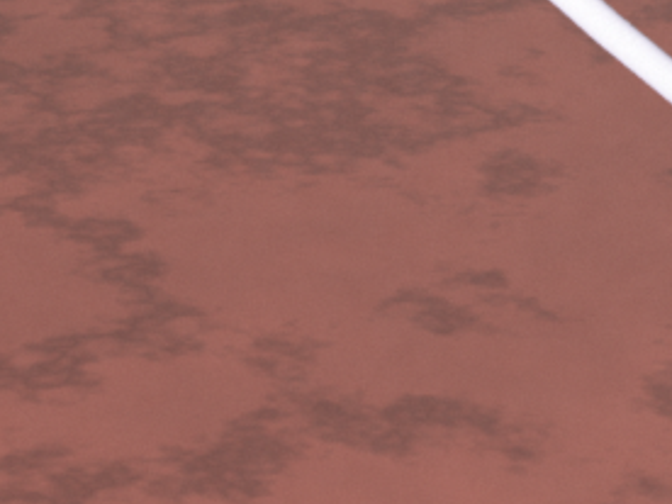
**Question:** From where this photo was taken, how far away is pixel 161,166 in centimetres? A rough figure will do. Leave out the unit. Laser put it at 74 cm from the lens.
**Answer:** 74

